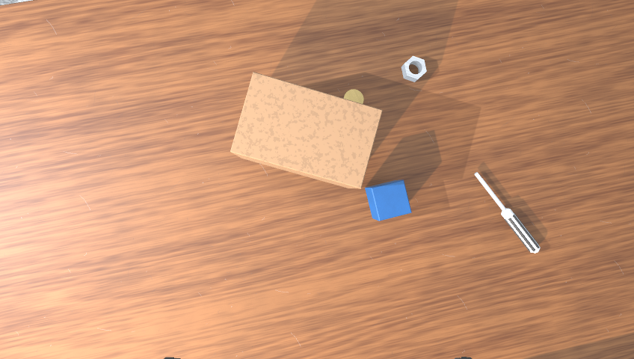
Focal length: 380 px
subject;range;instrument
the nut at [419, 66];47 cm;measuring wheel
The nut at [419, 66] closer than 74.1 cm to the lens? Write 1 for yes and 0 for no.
1

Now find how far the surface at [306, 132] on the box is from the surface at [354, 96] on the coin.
About 12.3 cm.

